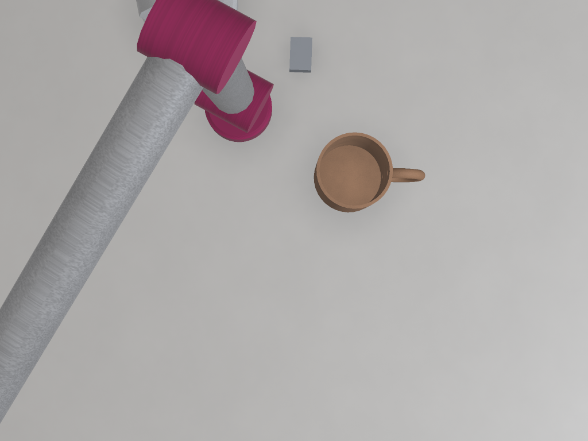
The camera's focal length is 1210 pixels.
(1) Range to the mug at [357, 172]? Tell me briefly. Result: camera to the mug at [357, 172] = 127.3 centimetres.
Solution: Using the given value, 127.3 centimetres.
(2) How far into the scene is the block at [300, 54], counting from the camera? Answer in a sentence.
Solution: That's 126.2 centimetres.
